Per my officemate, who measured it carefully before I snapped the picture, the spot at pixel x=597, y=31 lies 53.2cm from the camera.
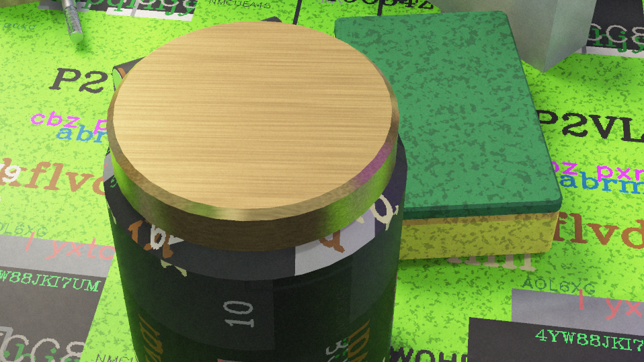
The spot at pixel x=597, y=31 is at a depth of 53.2cm.
